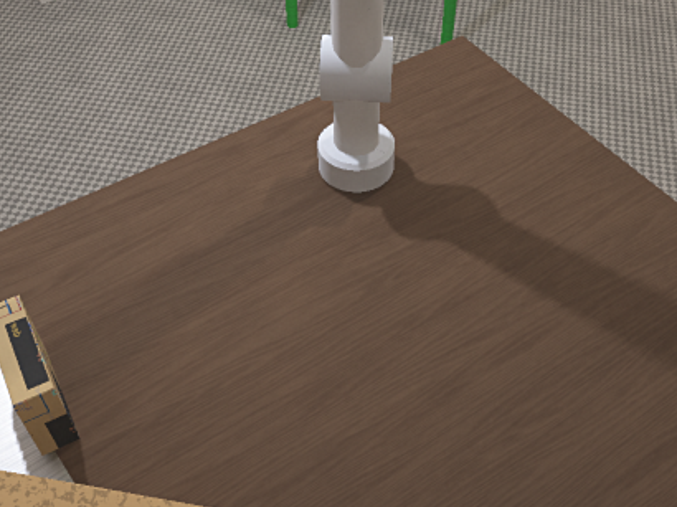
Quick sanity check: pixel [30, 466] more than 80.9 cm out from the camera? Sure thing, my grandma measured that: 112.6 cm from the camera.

yes

